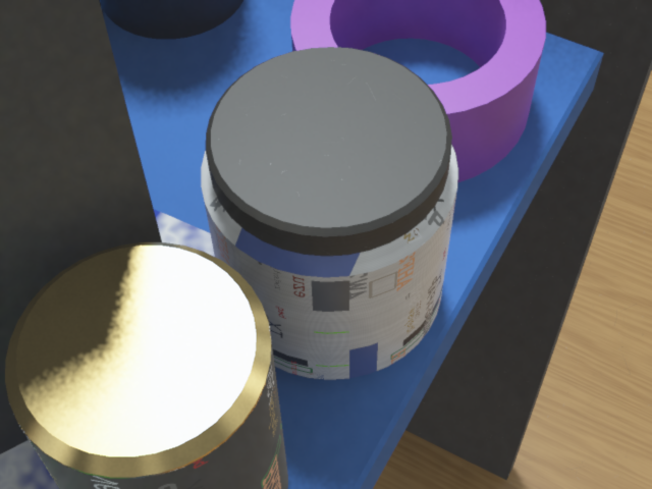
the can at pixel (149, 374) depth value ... 10.9 inches
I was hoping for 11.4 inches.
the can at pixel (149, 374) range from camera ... 10.9 inches
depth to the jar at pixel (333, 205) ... 12.7 inches
